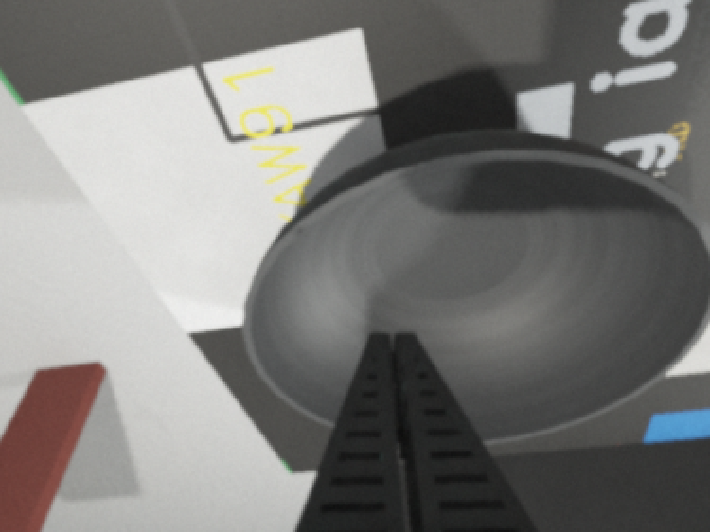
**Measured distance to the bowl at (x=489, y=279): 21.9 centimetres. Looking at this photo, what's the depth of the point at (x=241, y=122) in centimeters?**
The depth is 16.9 centimetres.

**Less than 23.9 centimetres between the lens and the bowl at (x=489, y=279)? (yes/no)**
Yes.

